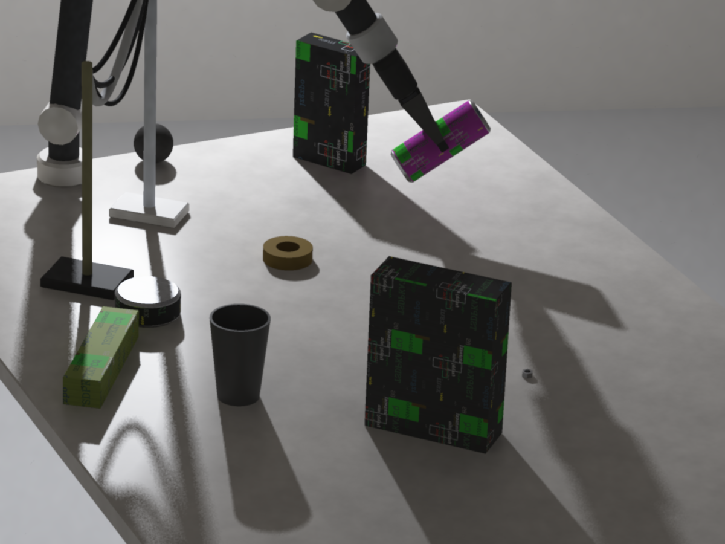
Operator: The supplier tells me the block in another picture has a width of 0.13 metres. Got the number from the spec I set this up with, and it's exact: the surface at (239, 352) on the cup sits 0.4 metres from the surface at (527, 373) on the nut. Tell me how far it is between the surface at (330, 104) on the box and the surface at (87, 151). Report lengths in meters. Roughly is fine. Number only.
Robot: 0.5
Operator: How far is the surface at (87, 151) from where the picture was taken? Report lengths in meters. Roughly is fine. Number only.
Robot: 4.4
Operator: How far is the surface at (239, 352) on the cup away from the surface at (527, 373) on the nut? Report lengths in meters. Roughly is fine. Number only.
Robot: 0.4
